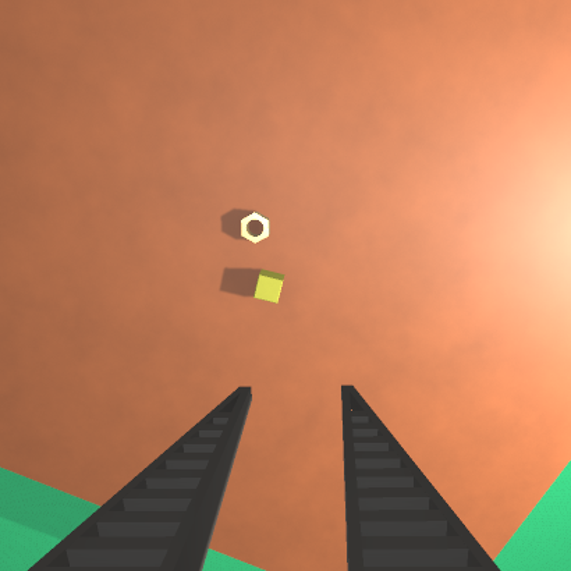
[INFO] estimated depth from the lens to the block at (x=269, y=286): 387mm.
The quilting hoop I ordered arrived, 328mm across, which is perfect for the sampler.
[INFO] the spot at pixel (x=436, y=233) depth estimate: 383mm.
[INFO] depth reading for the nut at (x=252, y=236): 385mm.
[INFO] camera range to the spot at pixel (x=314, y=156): 371mm.
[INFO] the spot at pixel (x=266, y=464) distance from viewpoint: 474mm.
